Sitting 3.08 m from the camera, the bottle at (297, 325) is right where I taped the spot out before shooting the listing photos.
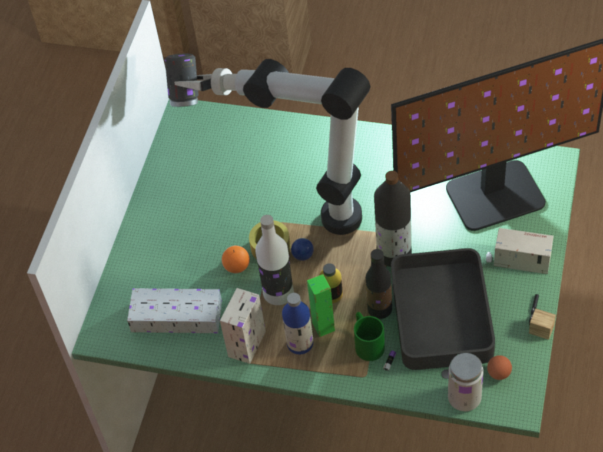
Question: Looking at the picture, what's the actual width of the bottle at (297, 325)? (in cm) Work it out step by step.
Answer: Depth ≈ 308.0 cm (your figure)
Endpoints: (284, 325), (310, 321)
Size in the image = √((310 - 284)² + (325 - 321)²) = 26 px
Focal length ≈ 1330 px
Actual size = depth × size in the image / focal length = 308.0 × 26 / 1330 = 6.0 cm
